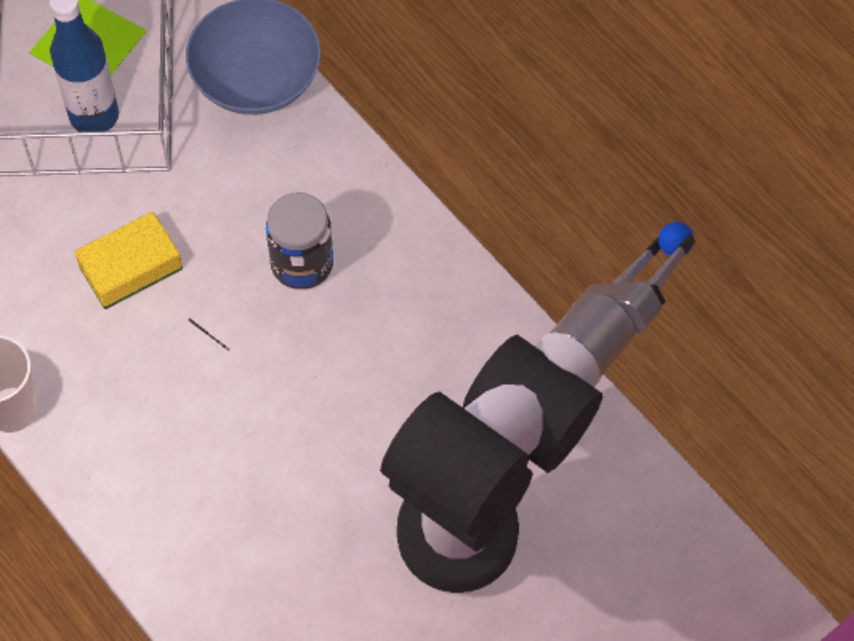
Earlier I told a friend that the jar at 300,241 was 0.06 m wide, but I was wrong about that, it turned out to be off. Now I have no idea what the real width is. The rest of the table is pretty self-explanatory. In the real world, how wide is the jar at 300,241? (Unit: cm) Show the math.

Depth ≈ 219.8 cm
Edges: (268, 243), (331, 238)
Span in the image = √((331 − 268)² + (243 − 238)²) = 63 px
Focal length ≈ 1990 px
Physical span = depth × span in the image / focal length = 219.8 × 63 / 1990 = 7.0 cm
